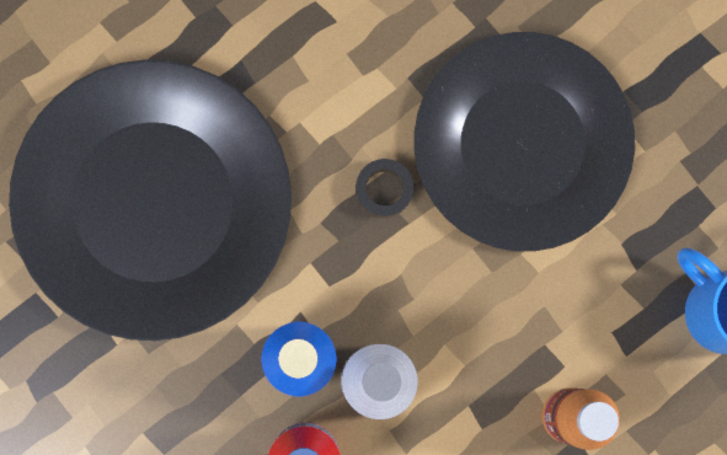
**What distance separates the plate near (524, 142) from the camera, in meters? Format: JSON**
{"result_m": 1.28}

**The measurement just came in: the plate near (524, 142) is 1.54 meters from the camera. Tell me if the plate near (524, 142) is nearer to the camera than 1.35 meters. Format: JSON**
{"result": false}

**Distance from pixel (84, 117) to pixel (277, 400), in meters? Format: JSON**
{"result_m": 0.36}

